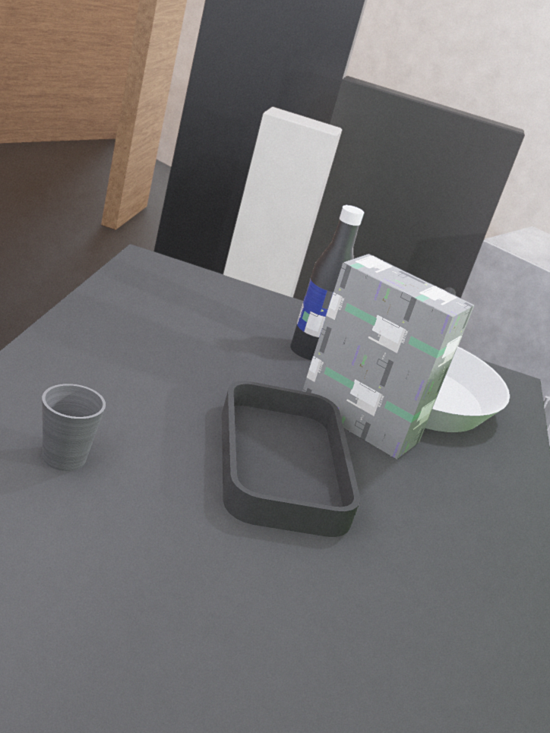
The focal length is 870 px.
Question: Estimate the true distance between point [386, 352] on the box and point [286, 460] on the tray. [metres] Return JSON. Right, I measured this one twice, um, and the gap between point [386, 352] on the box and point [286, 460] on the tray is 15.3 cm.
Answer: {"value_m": 0.153}

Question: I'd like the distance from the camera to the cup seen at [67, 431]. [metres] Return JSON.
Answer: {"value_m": 0.74}

